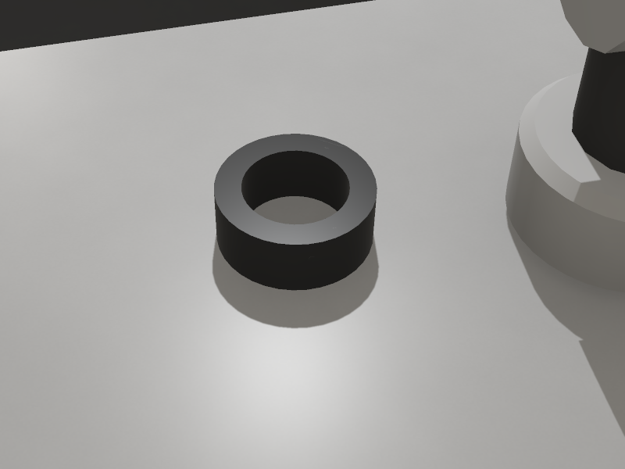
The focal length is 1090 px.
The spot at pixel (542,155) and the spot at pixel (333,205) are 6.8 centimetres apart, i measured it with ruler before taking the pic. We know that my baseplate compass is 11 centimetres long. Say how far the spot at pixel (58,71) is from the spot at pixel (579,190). 19.3 centimetres
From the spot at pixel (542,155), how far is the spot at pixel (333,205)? 6.8 centimetres
